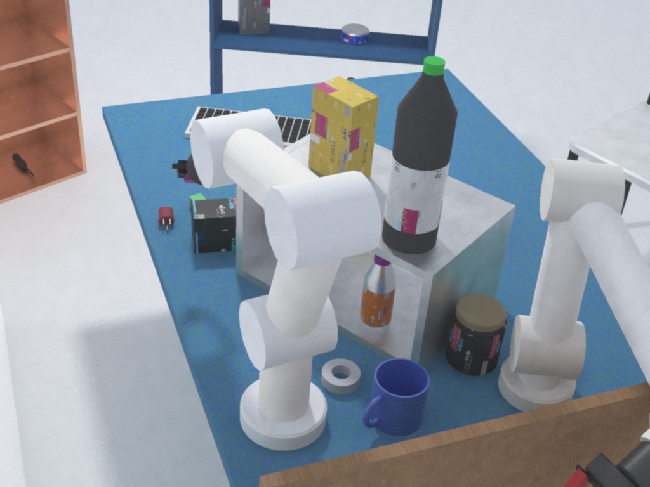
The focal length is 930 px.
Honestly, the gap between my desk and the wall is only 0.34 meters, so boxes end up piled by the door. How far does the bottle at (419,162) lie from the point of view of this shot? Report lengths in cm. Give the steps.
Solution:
Actual size ≈ 8.4 cm
Opposite edges: (392, 151), (449, 158)
Size in the image = √((449 − 392)² + (158 − 151)²) = 57 px
Distance = focal length × actual size ÷ size in the image = 930 × 8.4 ÷ 57 = 137.1 cm
